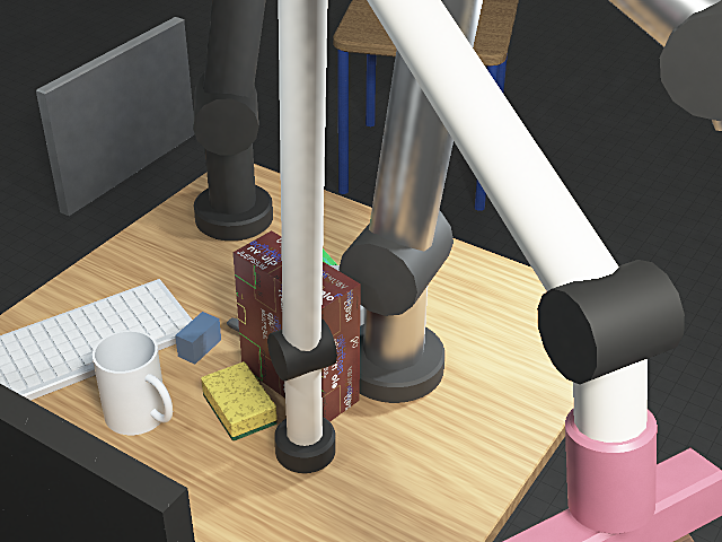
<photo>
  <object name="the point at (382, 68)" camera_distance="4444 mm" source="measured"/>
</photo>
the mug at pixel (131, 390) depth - 1579 mm.
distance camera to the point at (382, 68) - 4444 mm.
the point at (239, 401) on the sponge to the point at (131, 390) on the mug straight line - 167 mm.
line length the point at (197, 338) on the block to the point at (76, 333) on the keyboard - 217 mm.
